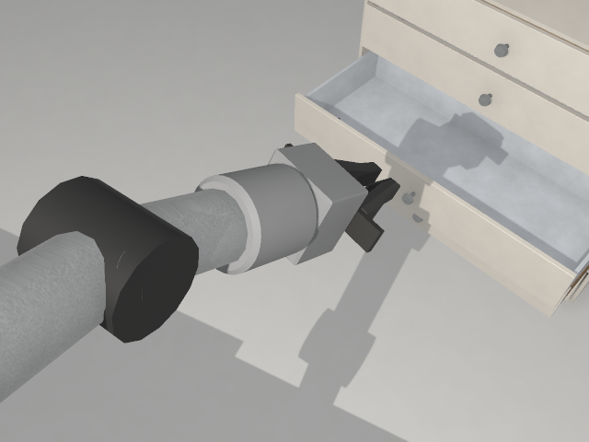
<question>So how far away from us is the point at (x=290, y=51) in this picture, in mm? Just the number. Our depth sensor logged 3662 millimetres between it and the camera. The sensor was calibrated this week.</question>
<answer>3662</answer>
